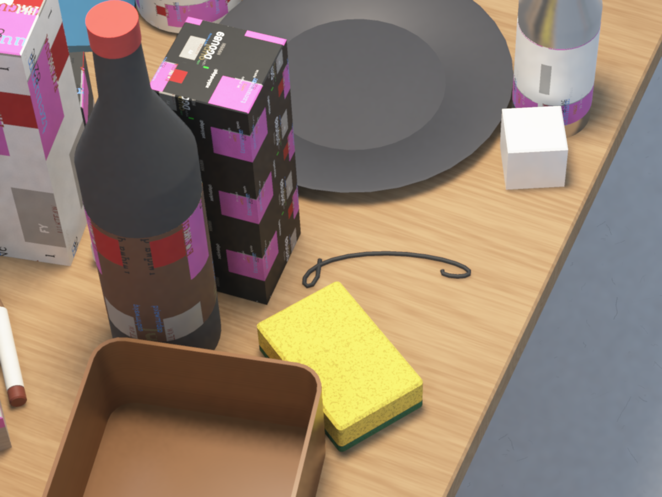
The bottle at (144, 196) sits 109.4 cm from the camera.
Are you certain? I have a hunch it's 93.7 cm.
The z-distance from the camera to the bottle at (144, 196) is 109.4 cm.
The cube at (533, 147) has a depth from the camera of 130.1 cm.
